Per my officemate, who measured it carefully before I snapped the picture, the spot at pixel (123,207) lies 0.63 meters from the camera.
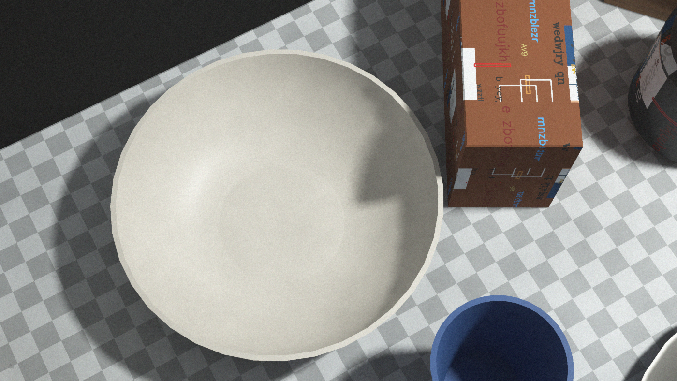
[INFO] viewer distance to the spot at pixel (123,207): 0.63 meters
